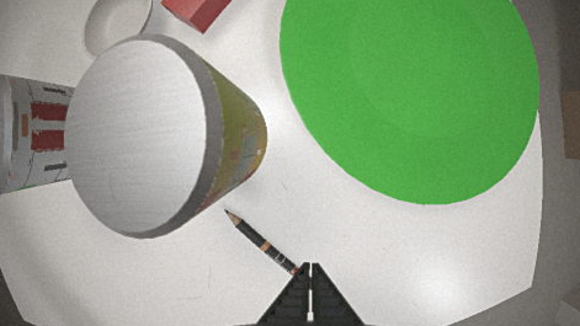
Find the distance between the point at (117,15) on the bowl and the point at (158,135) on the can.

7.9 inches

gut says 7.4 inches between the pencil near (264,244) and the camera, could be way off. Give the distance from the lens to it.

7.1 inches

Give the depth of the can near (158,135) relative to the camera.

3 inches

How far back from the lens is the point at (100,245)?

7.9 inches

